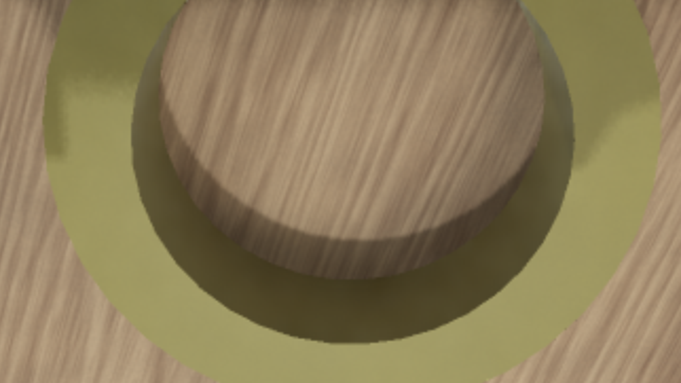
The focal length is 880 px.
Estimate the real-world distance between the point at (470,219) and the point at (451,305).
I'd say 0.022 m.
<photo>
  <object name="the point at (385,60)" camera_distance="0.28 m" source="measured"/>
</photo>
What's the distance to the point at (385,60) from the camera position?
That's 0.28 m.
